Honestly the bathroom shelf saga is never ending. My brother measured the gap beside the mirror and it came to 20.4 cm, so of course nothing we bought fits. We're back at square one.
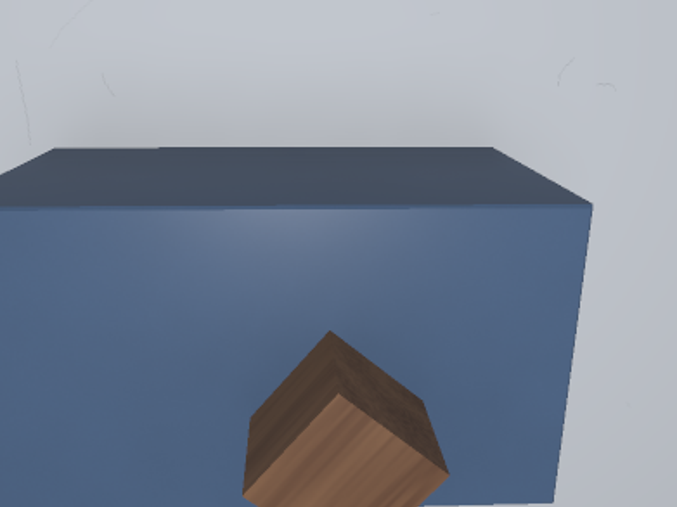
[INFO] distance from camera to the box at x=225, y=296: 16.9 cm
